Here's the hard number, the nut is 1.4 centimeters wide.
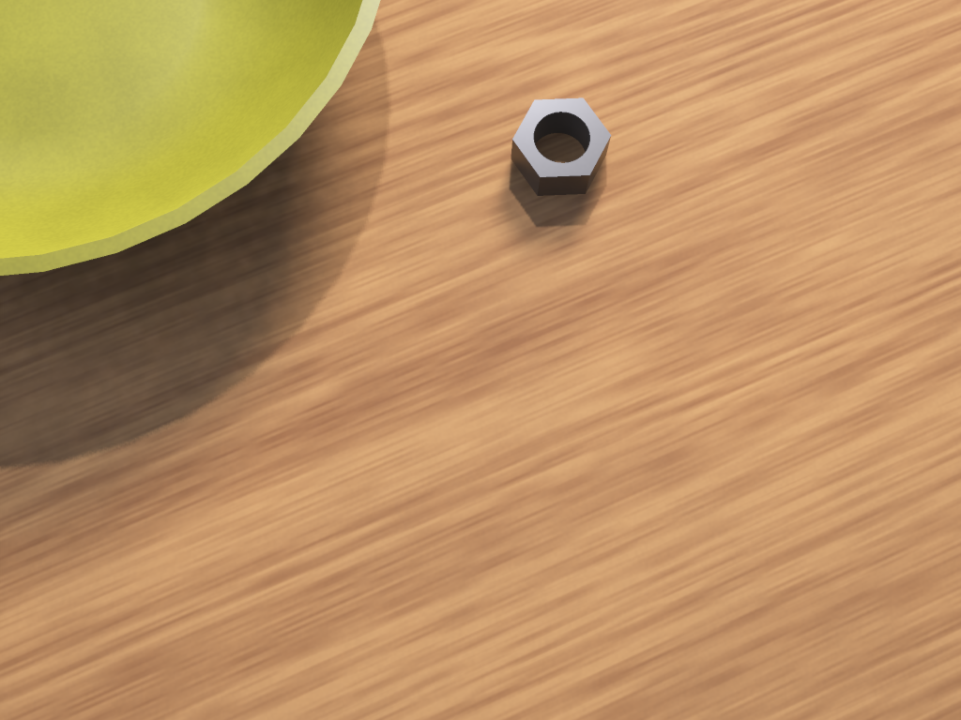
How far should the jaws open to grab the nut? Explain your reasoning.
Physical size ≈ 1.4 cm, as given
So the width is 1.4 cm.
